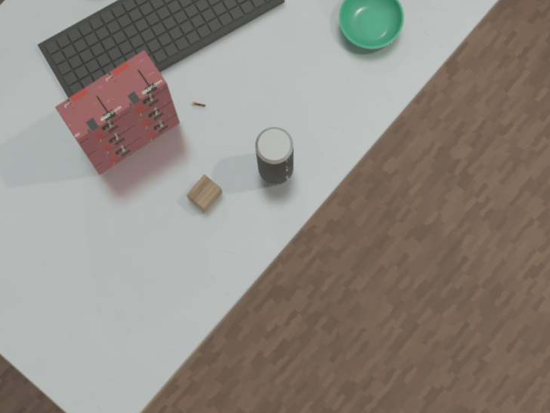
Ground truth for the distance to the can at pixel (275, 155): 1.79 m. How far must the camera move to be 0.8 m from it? 0.99 m
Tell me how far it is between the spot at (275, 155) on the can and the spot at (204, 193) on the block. 0.15 m
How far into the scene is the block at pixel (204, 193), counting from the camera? 1.88 m
